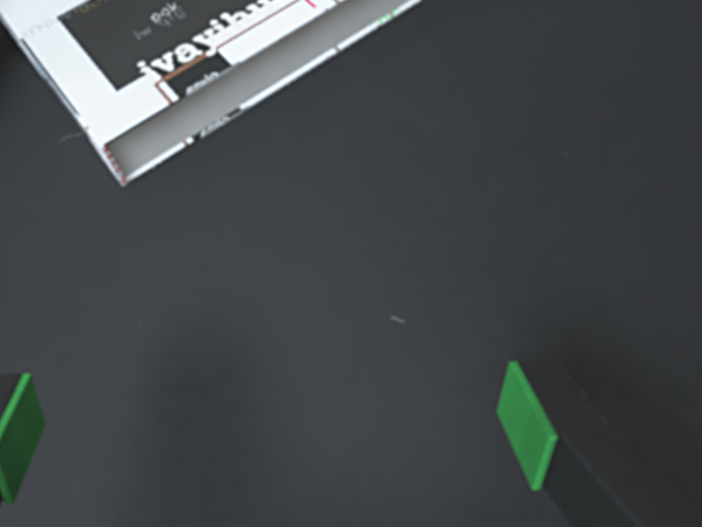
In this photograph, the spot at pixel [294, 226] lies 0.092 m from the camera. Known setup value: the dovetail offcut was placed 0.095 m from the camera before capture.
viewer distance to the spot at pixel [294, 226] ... 0.092 m
